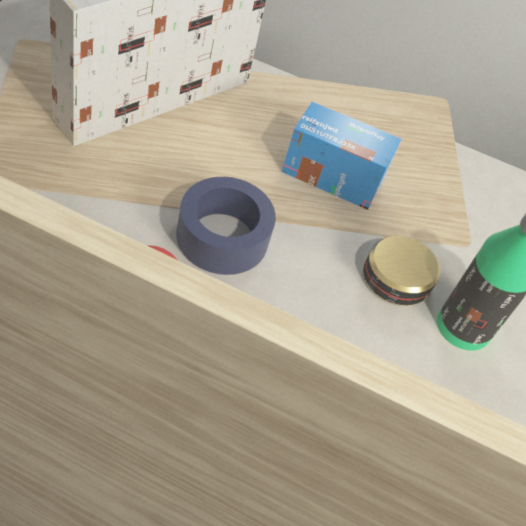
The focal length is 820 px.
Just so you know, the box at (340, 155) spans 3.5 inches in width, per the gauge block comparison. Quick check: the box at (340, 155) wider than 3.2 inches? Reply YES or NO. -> YES
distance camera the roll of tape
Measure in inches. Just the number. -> 28.6
